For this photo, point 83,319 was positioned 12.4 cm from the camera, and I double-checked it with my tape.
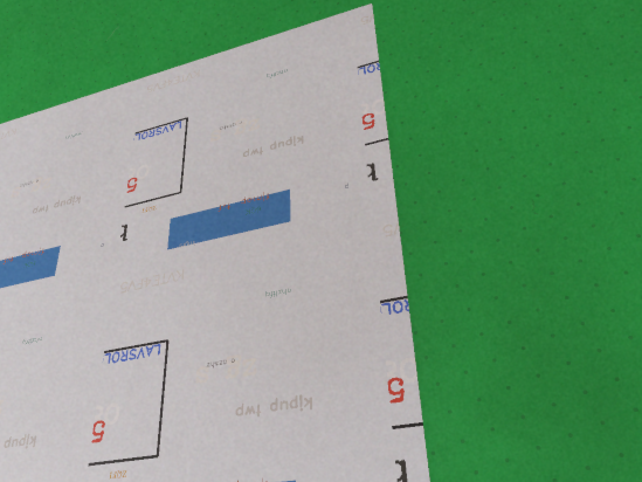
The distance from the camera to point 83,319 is 12.4 cm.
